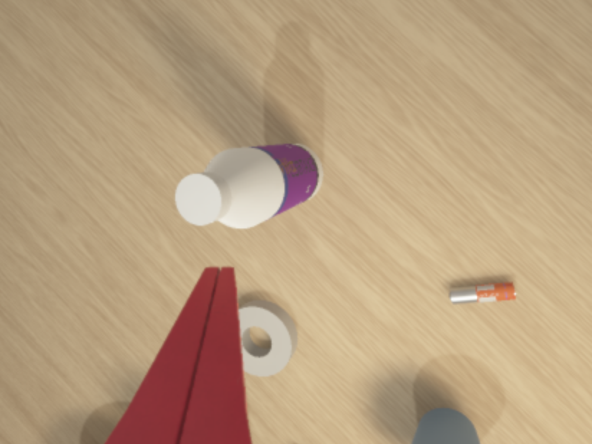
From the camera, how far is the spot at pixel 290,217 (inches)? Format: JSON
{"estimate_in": 17.1}

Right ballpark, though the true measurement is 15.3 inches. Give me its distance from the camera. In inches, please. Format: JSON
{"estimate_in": 15.3}

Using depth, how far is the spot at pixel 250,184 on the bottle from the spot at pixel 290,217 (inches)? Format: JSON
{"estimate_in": 5.3}

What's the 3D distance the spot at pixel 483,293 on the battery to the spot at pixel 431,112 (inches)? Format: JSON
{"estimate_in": 5.5}

